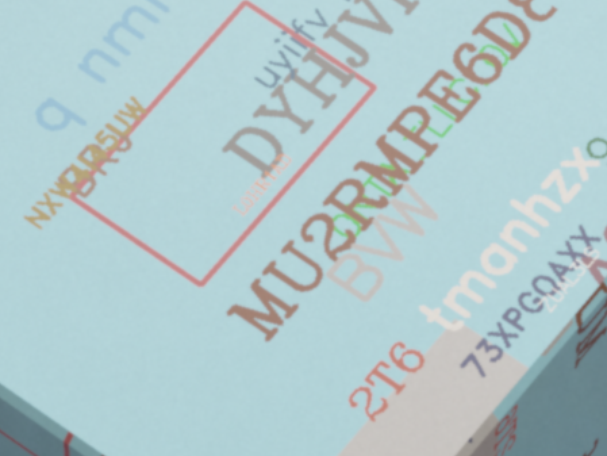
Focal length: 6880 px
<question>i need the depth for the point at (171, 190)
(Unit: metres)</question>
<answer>~0.6m</answer>
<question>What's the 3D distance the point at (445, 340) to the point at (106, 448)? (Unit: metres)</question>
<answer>~0.03m</answer>
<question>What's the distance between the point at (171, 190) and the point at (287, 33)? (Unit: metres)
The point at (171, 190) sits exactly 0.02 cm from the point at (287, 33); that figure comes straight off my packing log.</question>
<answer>I think there's been a mix-up: it looks like 0.02m, not 0.02 cm.</answer>
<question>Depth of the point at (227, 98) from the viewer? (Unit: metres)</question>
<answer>~0.61m</answer>
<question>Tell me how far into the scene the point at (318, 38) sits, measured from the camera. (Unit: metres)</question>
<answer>~0.61m</answer>
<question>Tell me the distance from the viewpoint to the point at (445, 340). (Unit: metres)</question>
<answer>~0.6m</answer>
